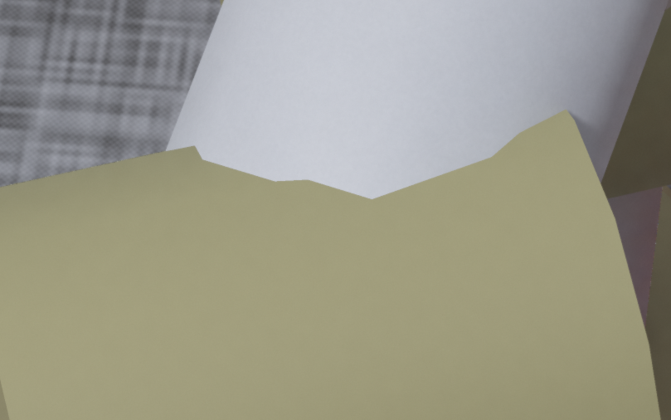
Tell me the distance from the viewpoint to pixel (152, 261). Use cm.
53.5cm.
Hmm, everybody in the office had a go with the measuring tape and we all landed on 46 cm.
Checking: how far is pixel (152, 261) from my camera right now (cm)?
46cm.
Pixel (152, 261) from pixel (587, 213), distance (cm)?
5.6cm.
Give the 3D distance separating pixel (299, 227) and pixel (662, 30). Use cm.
10.2cm.
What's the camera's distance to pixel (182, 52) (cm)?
73.1cm.
